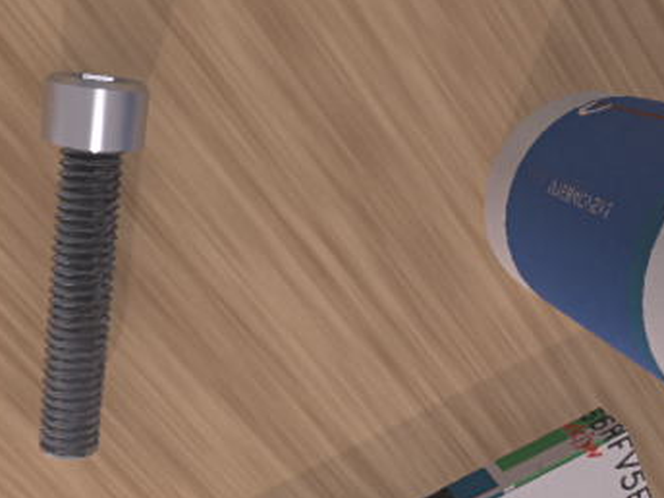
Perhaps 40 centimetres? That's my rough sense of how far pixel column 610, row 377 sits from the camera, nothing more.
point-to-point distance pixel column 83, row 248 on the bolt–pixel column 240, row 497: 9.2 centimetres.
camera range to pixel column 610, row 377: 29.4 centimetres.
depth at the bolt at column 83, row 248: 22.8 centimetres.
